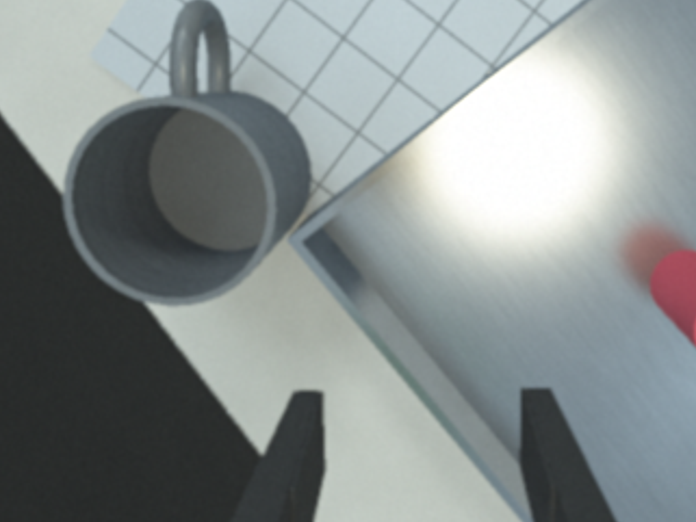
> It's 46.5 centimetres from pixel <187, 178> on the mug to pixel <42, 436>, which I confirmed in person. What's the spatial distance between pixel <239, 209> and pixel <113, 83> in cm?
about 8.1 cm
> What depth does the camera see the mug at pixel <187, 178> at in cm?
about 34.3 cm
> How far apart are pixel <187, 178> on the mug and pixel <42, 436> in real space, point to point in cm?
46.5 cm
